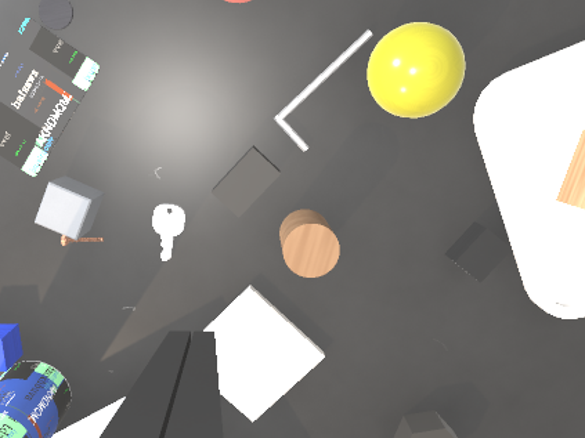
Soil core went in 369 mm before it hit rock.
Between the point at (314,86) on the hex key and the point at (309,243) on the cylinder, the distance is 98 mm.
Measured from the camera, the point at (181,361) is 100 mm away.
